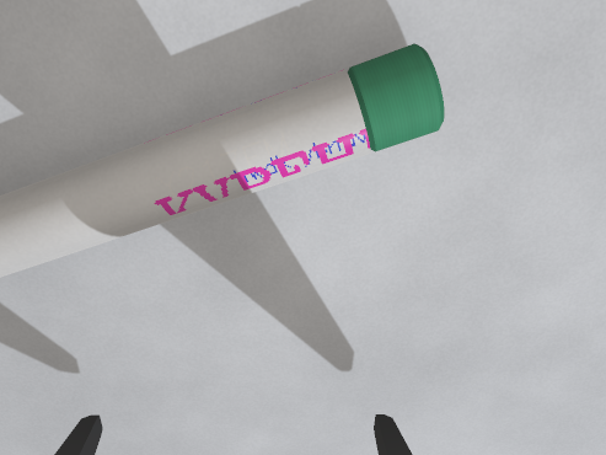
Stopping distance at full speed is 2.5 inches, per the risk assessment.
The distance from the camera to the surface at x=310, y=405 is 5.6 inches.
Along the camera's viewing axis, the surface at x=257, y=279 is 4.7 inches out.
